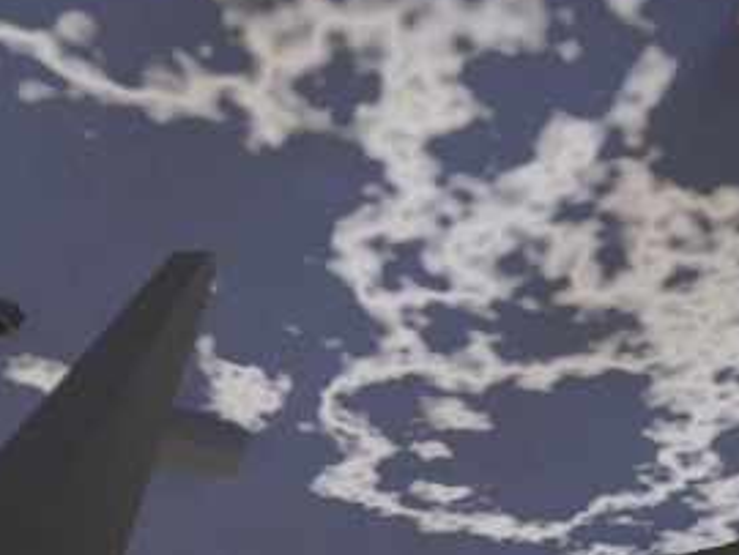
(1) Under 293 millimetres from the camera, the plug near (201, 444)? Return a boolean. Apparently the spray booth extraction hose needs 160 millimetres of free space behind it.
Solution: true
